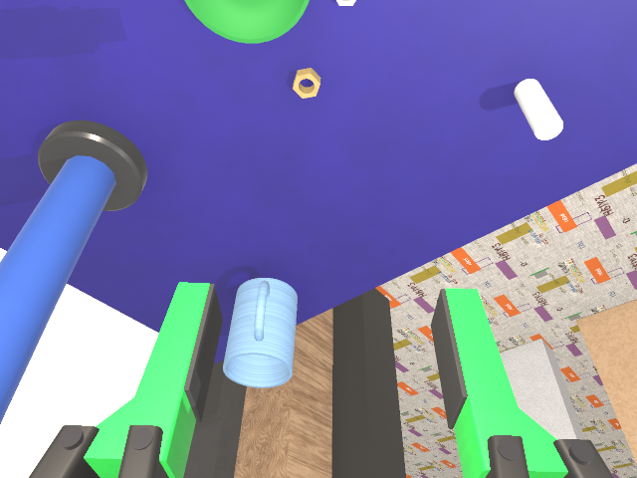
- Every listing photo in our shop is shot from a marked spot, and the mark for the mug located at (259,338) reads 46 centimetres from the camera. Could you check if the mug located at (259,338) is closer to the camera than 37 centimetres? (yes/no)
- No.
